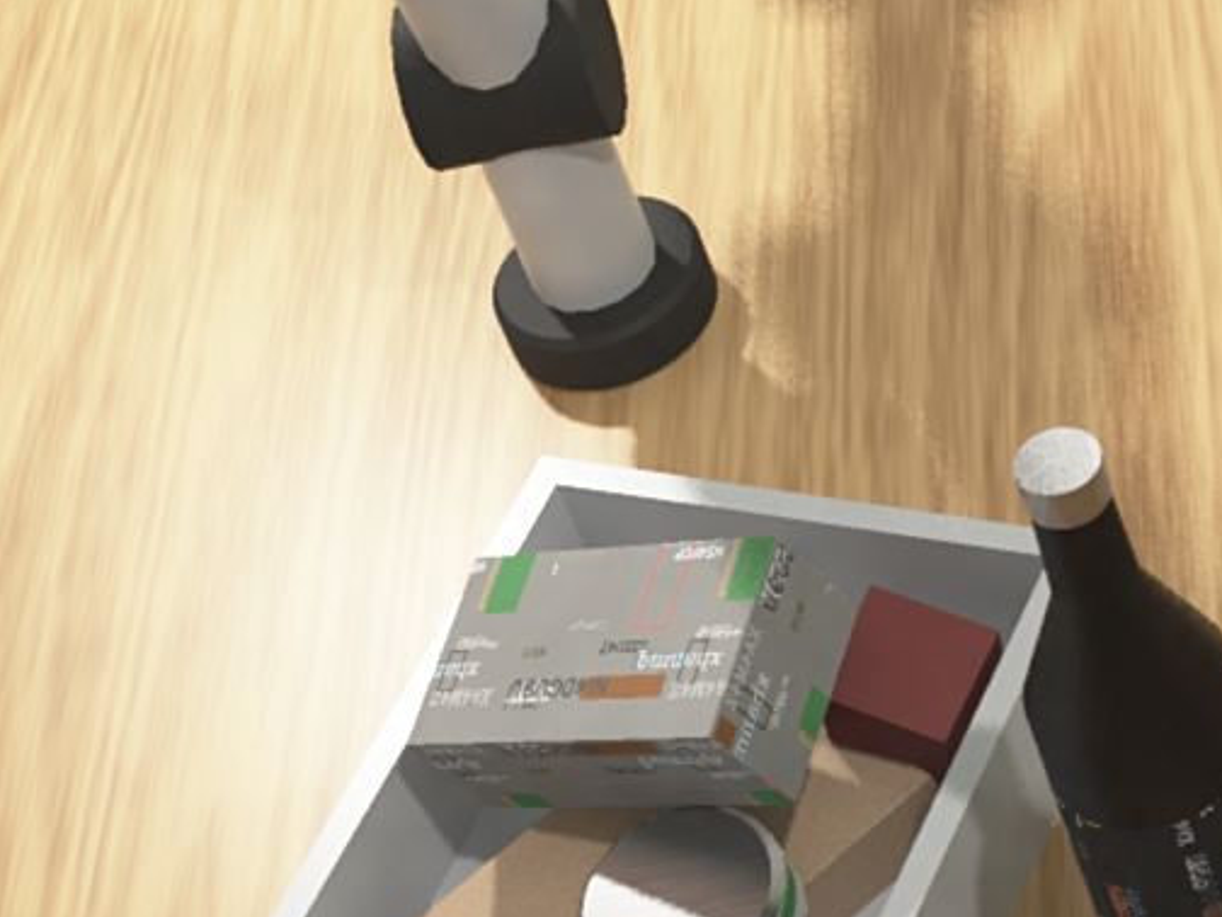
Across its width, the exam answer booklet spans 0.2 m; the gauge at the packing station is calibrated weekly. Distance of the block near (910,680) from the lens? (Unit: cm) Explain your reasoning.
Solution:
Real size ≈ 5.7 cm
Endpoints: (845, 659), (976, 709)
Apparent size = sqrt((976 - 845)^2 + (709 - 659)^2) = 140 px
Focal length ≈ 3870 px
Depth = focal length * real size / apparent size = 3870 * 5.7 / 140 = 157.6 cm
